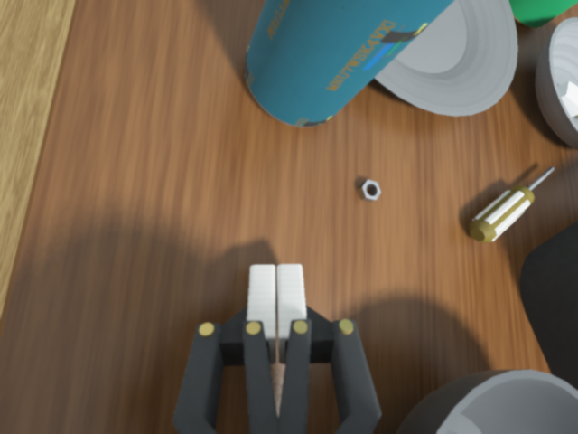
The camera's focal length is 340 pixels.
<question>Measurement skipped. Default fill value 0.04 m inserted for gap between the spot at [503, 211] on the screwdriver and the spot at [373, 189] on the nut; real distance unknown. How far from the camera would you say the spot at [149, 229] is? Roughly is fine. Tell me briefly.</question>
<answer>Maybe 0.13 m.</answer>
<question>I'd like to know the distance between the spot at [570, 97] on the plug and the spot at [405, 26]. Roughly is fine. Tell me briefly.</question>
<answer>They're about 0.21 m apart.</answer>
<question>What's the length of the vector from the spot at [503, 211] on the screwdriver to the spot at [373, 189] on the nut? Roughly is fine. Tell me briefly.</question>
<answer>Approximately 0.08 m.</answer>
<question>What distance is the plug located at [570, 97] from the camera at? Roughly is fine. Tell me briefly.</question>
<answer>Roughly 0.23 m.</answer>
